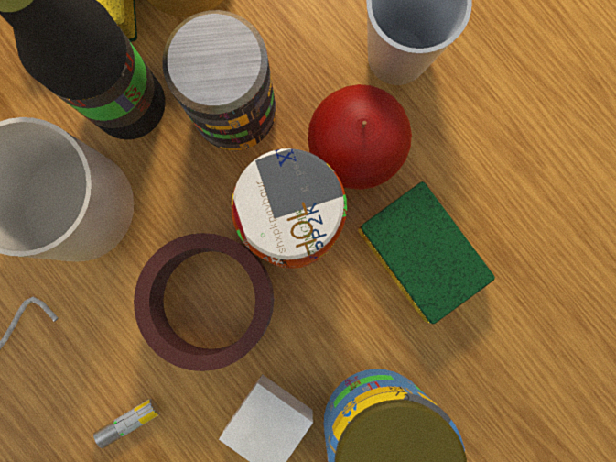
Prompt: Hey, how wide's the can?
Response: Approx. 6.2 cm

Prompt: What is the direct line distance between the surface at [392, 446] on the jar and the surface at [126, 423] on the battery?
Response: Approx. 22.1 cm

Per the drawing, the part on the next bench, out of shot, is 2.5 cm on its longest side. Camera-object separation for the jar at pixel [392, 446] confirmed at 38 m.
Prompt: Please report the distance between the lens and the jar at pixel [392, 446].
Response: Roughly 37.9 cm. The 38 m figure must have the wrong number or unit.

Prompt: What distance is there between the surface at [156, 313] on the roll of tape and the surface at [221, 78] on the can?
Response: Approx. 18.3 cm

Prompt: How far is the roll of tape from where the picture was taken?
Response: Approx. 49 cm

